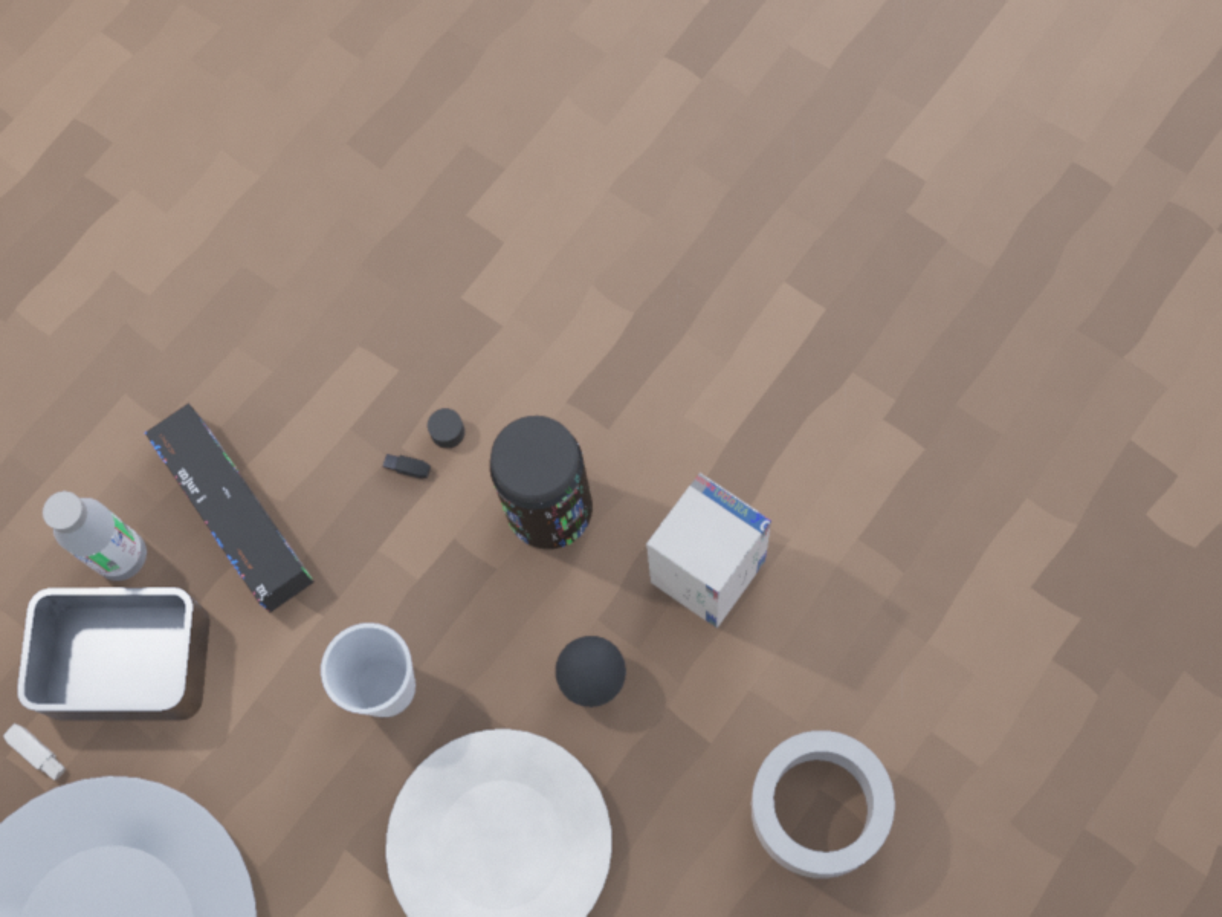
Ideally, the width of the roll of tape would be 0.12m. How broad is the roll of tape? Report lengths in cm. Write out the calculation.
Distance ≈ 121.1 cm
Edge pixels: (752, 804), (892, 804)
Span in the image = 892 - 752 = 140 px
Focal length ≈ 1600 px
True span = distance * span in the image / focal length = 121.1 * 140 / 1600 = 10.6 cm
